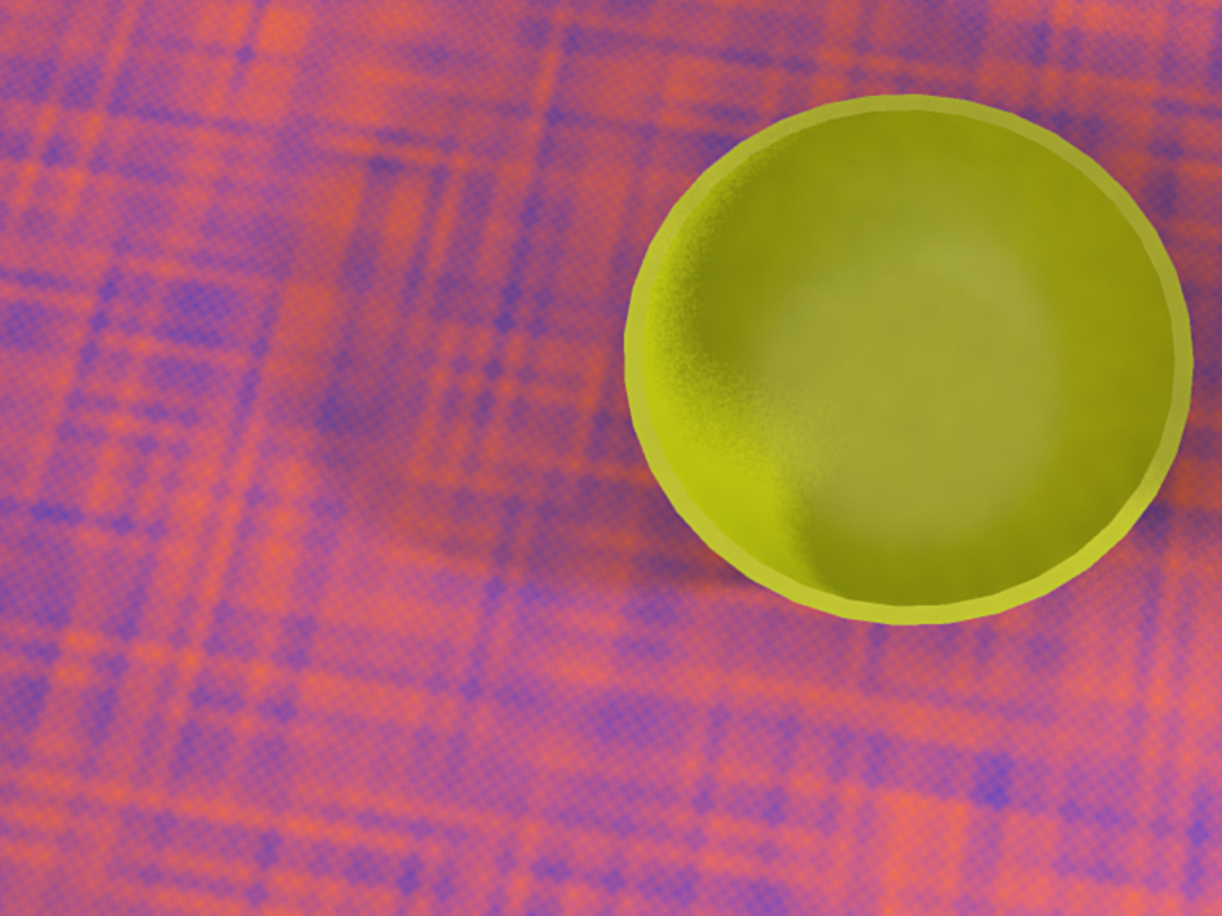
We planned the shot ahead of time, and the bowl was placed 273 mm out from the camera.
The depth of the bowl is 273 mm.
